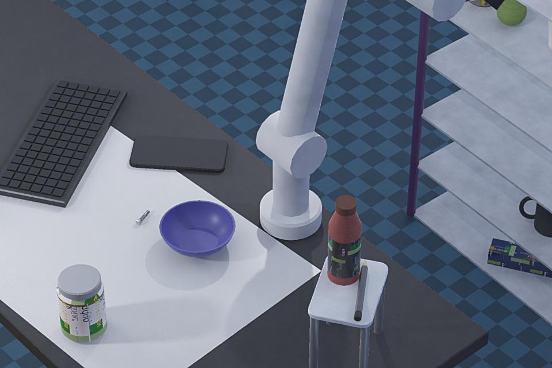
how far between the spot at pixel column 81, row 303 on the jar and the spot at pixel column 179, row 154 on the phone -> 45 cm
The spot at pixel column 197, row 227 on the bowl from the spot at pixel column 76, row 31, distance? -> 58 cm
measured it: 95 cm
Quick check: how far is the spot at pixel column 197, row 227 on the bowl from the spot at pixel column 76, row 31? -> 95 cm
